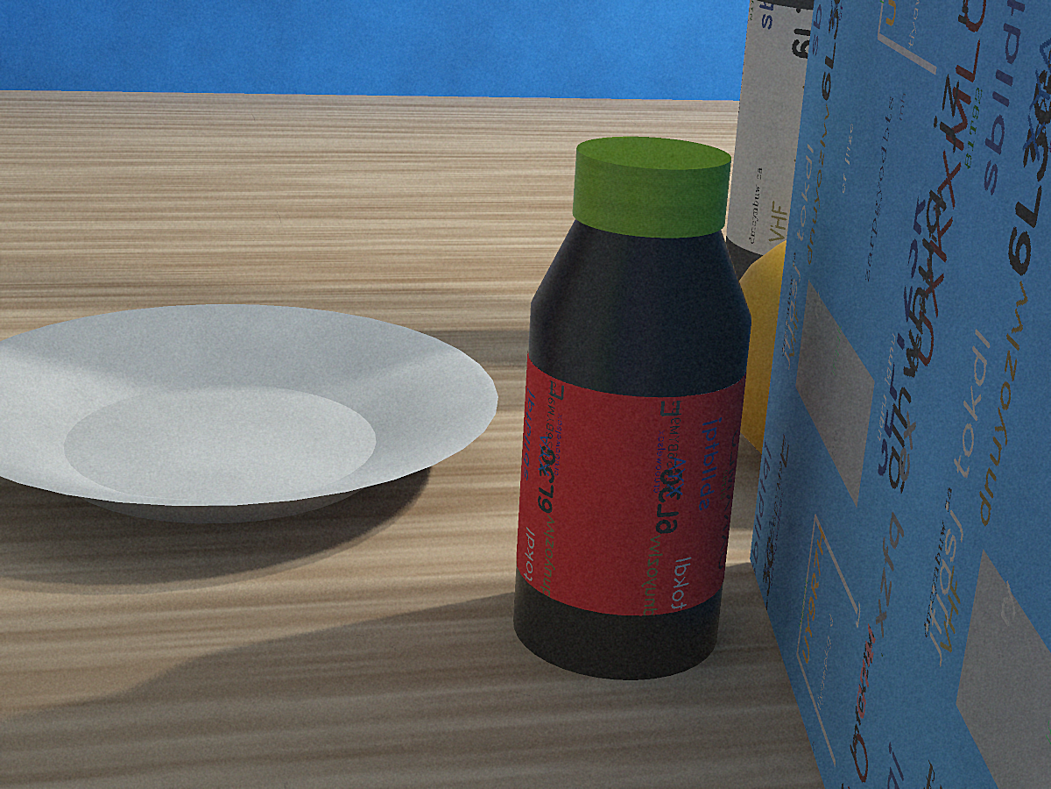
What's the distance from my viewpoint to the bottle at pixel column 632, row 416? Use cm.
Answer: It's about 29.2 cm away.
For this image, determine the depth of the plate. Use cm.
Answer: I'd estimate 42.9 cm.
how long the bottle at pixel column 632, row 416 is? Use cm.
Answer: Roughly 11 cm.
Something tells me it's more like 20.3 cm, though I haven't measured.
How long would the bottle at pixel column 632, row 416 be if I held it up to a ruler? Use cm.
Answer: Around 11 cm long.
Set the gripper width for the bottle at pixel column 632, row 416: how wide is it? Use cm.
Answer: 4.3 cm wide.
